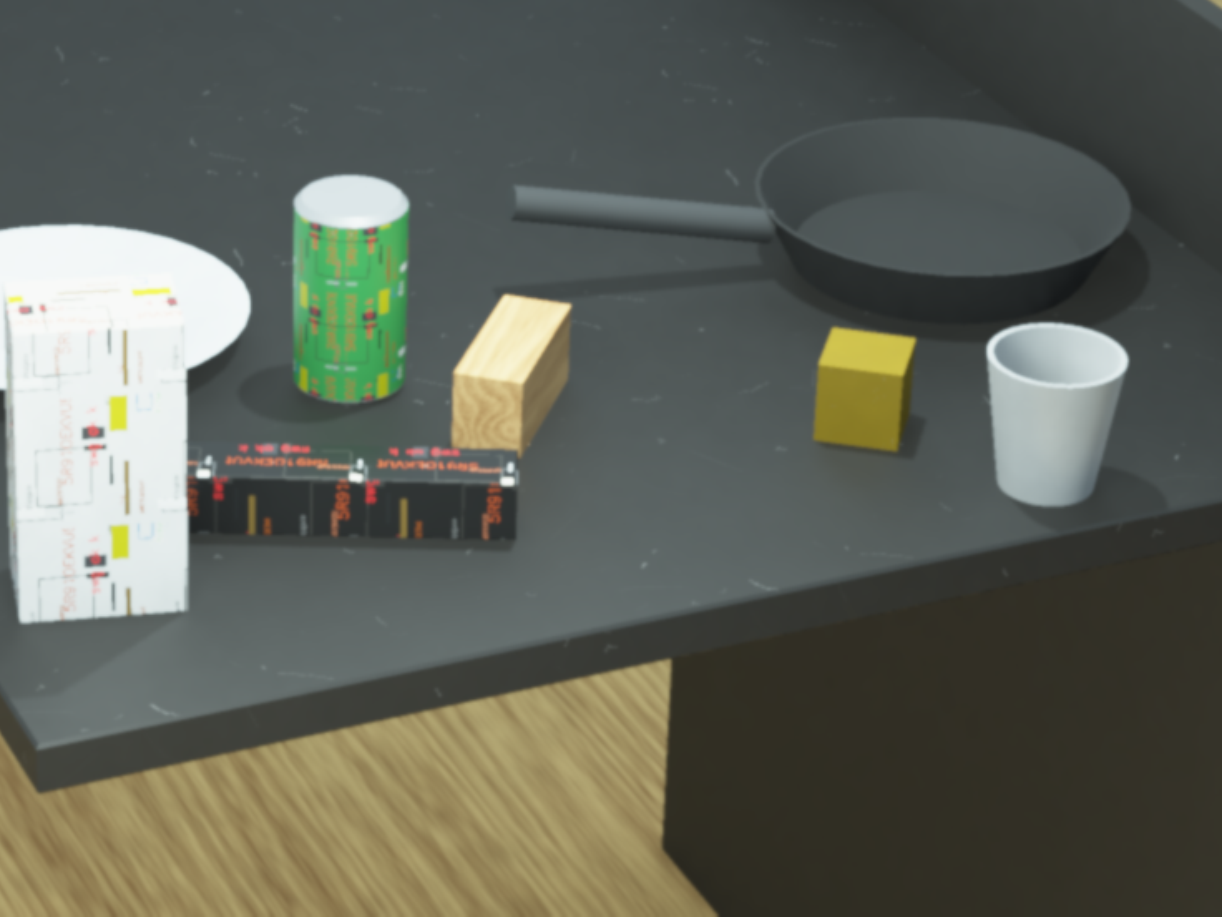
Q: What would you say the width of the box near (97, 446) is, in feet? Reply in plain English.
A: The span of the box near (97, 446) from edge to edge is 0.3 feet.
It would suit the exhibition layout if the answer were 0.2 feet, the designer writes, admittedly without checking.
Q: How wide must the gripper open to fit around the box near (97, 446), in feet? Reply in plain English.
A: The box near (97, 446) has a width of 0.3 feet.
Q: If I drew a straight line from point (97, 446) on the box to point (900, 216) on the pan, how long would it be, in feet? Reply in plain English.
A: Going straight from point (97, 446) on the box to point (900, 216) on the pan covers 2.3 feet.
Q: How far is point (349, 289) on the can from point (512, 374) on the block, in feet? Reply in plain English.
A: Point (349, 289) on the can and point (512, 374) on the block are 0.4 feet apart.
